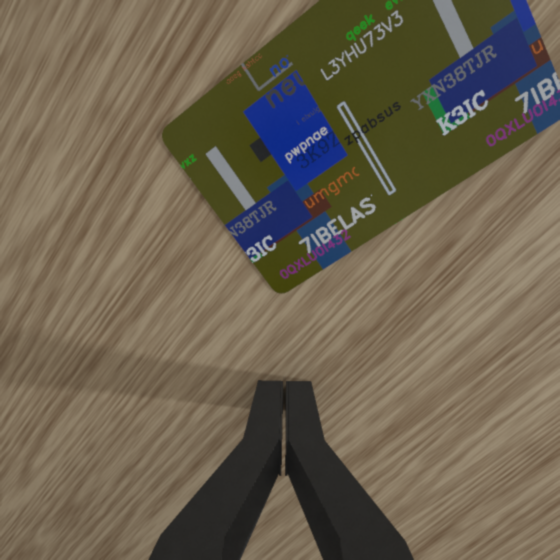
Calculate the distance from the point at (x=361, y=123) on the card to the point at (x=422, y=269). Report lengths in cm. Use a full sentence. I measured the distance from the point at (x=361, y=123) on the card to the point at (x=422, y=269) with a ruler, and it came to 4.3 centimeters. As the crow flies, the point at (x=361, y=123) on the card to the point at (x=422, y=269) is 4.3 centimeters.
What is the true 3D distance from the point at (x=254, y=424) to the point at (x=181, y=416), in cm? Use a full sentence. The Euclidean distance from the point at (x=254, y=424) to the point at (x=181, y=416) measures 3.7 centimeters.
